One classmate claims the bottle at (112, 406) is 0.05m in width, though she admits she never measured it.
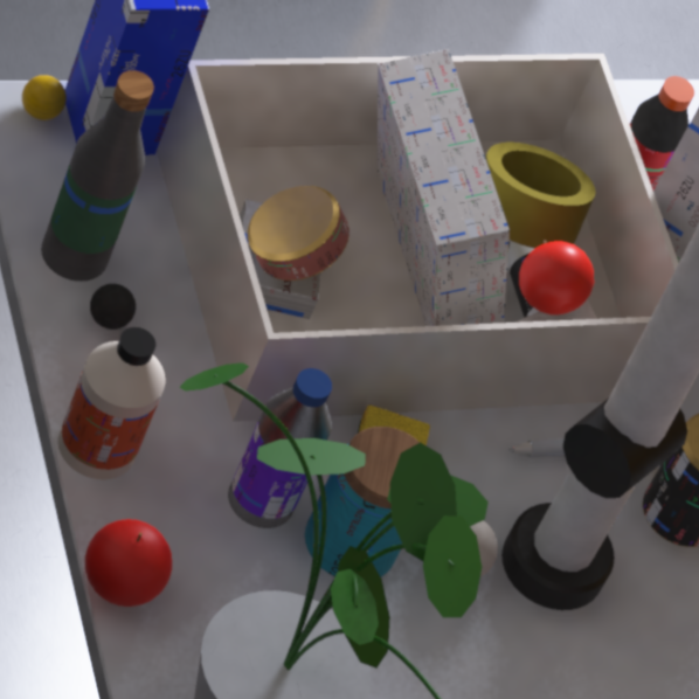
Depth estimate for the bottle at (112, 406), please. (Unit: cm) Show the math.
True size: about 6.6 cm
Opposite edges: (75, 387), (150, 417)
Apparent size = sqrt((150 - 75)^2 + (417 - 387)^2) = 81 px
Focal length: about 4040 px
Depth = focal length * true size / apparent size = 4040 * 6.6 / 81 = 329.2 cm
